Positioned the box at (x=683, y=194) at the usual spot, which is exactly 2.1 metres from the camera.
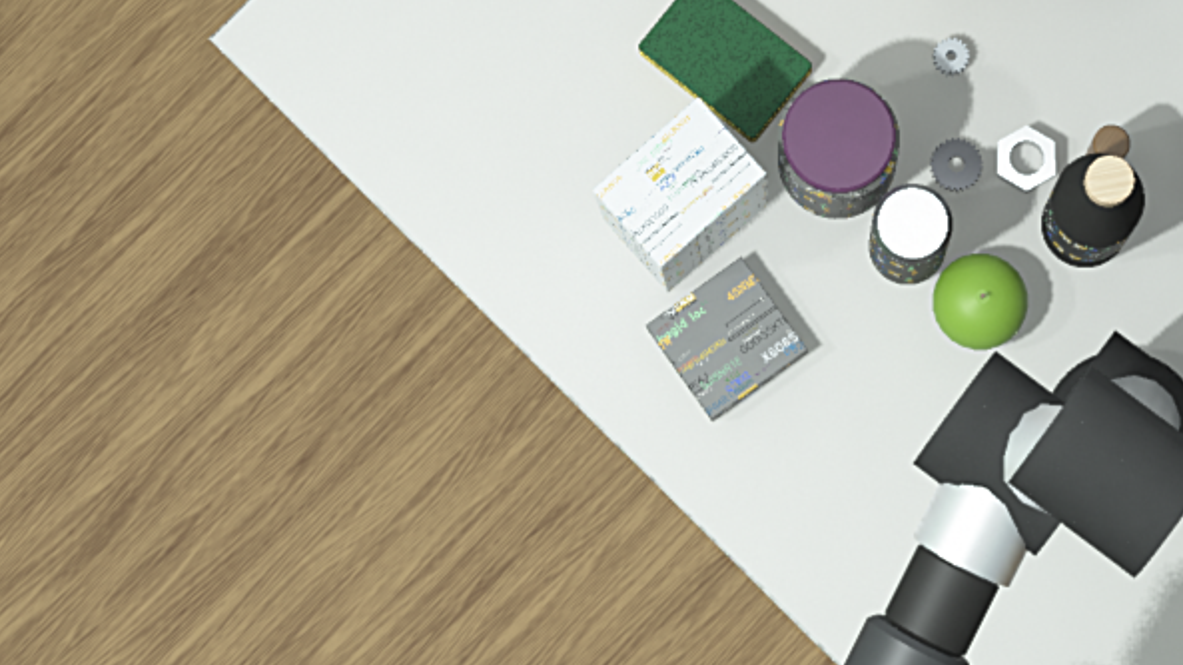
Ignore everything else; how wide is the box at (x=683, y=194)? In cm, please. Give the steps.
Distance from the camera ≈ 210.0 cm (from the question)
Opposite edges: (627, 243), (739, 144)
Apparent span = √((739 - 627)² + (243 - 144)²) = 149 px
Focal length ≈ 4040 px
Real span = distance from the camera × apparent span / focal length = 210.0 × 149 / 4040 = 7.7 cm
